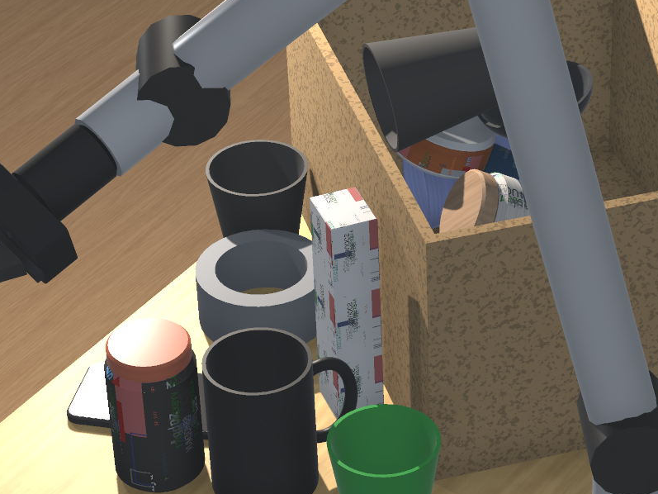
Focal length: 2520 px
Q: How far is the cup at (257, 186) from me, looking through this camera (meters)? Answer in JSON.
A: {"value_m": 2.17}
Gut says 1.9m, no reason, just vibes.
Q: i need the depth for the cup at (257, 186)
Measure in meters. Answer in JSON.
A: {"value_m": 2.17}
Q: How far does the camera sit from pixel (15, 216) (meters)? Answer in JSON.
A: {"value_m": 1.53}
